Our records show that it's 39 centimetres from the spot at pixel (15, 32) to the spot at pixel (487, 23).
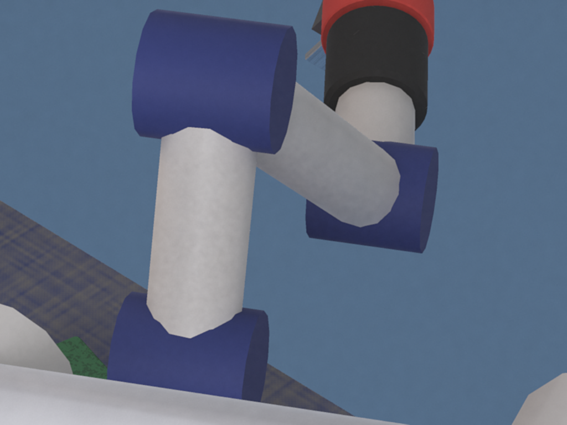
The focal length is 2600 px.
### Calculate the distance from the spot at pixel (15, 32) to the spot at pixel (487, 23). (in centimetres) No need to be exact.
39 centimetres

